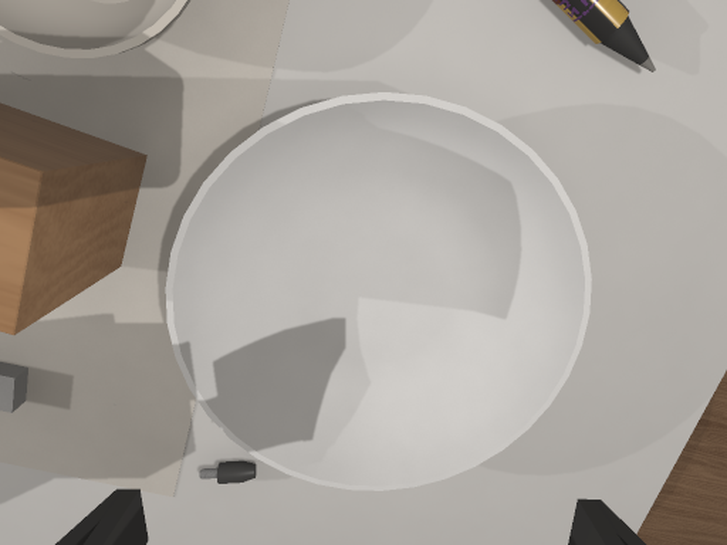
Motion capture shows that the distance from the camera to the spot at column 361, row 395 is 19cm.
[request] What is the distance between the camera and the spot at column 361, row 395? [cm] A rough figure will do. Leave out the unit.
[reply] 19
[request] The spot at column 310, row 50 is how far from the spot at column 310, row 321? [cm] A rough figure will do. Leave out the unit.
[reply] 10
